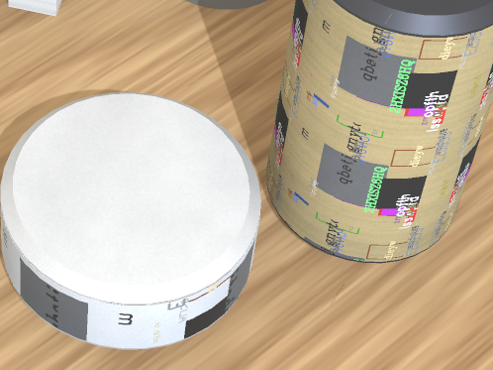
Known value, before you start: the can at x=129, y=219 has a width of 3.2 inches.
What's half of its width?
Going by the figure you gave, it's 1.6 inches.
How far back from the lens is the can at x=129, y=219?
20.6 inches.
